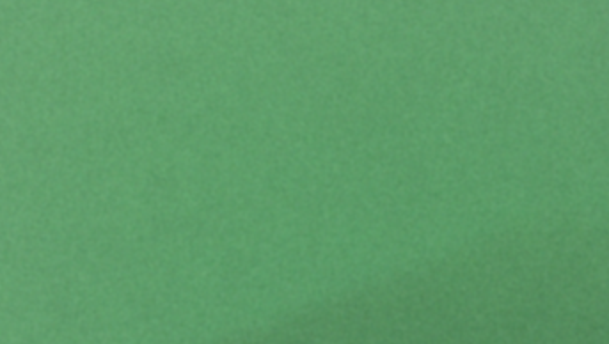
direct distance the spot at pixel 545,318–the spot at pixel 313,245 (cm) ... 4.9
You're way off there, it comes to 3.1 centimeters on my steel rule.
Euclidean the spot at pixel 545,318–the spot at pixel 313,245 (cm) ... 3.1
